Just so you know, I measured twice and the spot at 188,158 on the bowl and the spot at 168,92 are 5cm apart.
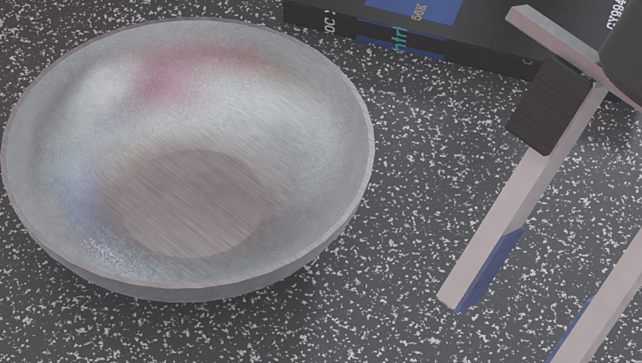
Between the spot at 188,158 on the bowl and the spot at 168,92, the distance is 5cm.
